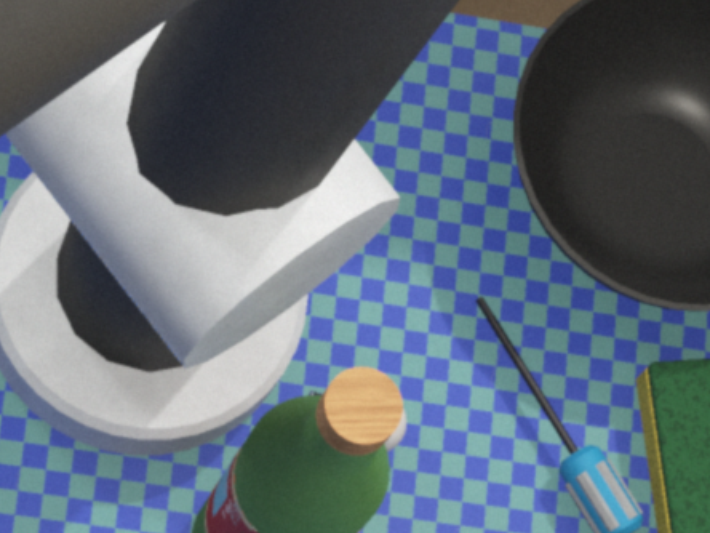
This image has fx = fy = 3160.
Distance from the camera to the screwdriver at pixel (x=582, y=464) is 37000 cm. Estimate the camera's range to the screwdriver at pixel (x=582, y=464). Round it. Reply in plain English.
About 142 cm, going by the photo. Is 37000 cm a typo?

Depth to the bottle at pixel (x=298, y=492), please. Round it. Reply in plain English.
About 124 cm from the camera.

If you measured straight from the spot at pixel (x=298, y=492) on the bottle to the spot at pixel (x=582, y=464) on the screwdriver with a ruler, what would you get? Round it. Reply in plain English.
They're about 22 cm apart.

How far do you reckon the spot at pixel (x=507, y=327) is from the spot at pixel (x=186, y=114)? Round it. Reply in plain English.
That's roughly 34 cm.

